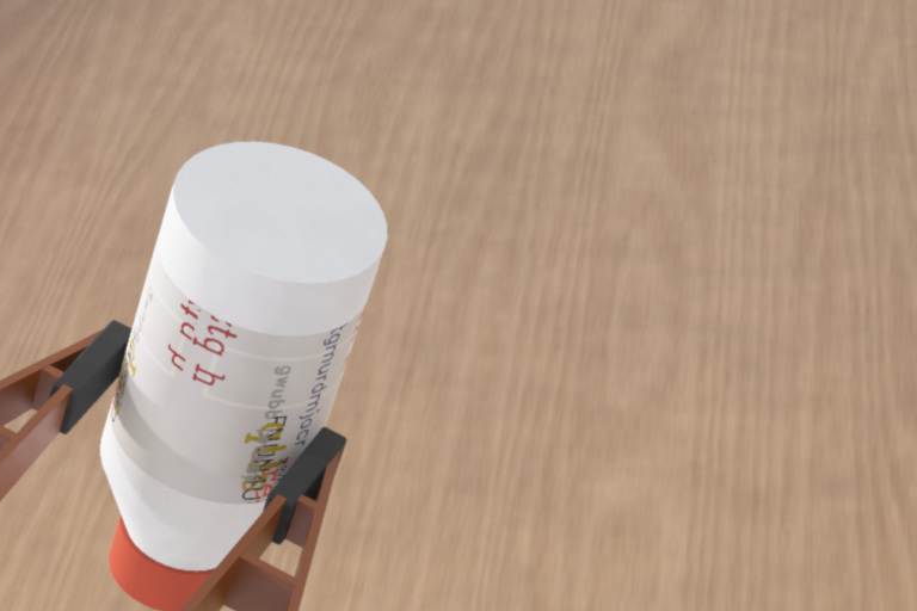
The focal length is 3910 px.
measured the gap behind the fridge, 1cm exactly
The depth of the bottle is 84.5cm.
